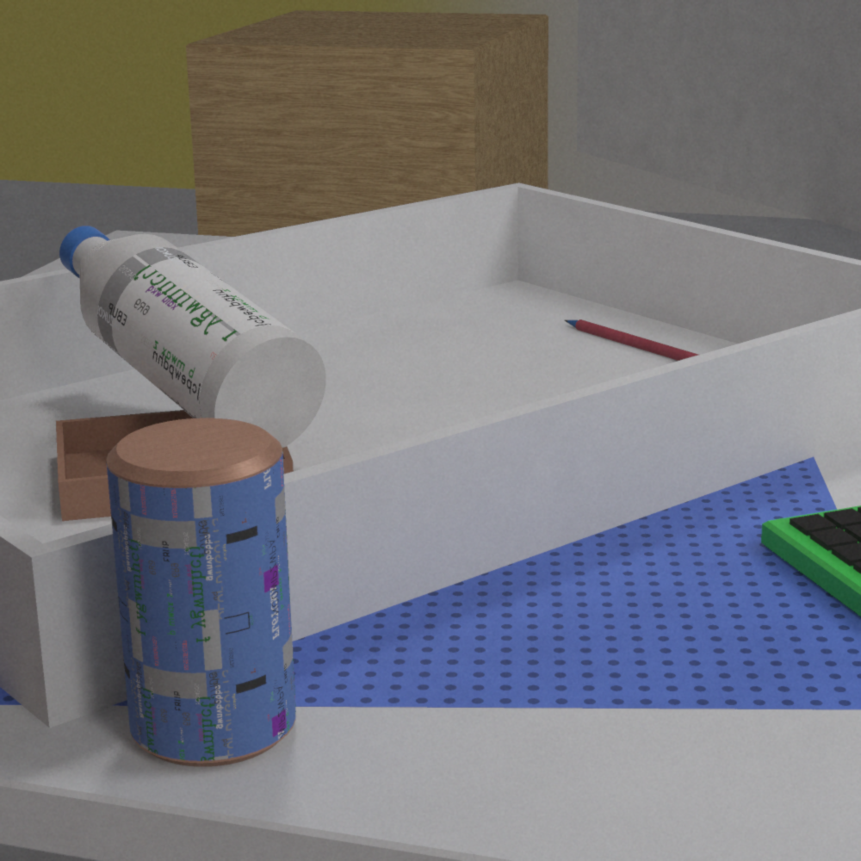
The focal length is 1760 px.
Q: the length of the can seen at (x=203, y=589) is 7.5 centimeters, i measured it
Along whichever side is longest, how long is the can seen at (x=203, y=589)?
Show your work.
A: Actual size = 7.5 cm (given)
There's nothing to calculate: the length is 7.5 cm.
